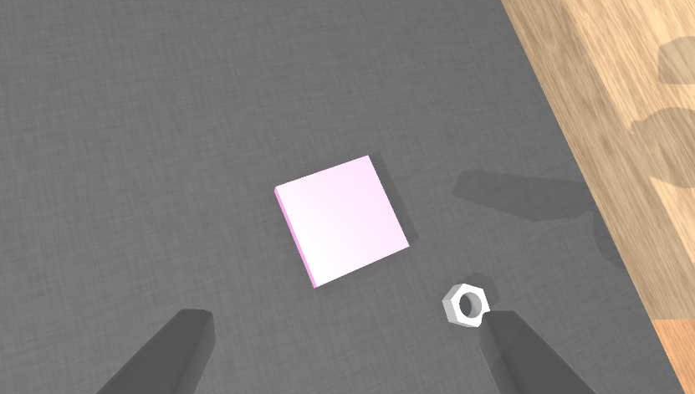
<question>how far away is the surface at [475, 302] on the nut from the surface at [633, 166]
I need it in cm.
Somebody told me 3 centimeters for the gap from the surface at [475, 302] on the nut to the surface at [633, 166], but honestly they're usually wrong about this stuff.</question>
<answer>52 centimeters</answer>
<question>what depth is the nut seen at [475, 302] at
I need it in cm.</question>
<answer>23 centimeters</answer>
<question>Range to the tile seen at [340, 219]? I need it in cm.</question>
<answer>22 centimeters</answer>
